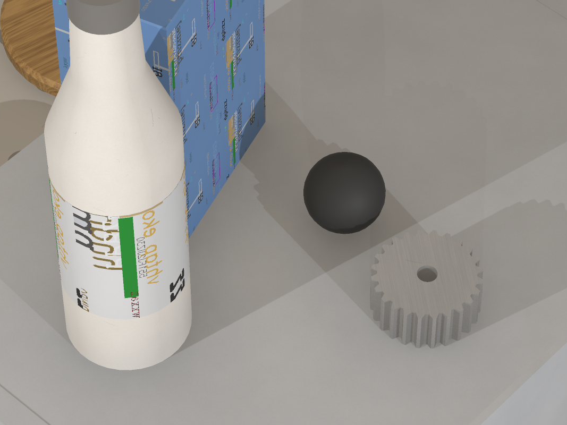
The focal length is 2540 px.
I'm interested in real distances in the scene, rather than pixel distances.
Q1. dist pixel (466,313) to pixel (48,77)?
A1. Looks like 55 centimeters.

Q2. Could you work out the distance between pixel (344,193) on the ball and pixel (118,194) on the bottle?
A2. Roughly 15.8 centimeters in a straight line.

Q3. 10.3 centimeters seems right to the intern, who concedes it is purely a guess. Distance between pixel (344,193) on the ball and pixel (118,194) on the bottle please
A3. ~15.8 centimeters

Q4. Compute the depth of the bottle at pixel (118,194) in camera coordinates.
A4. It's about 108.6 centimeters away.

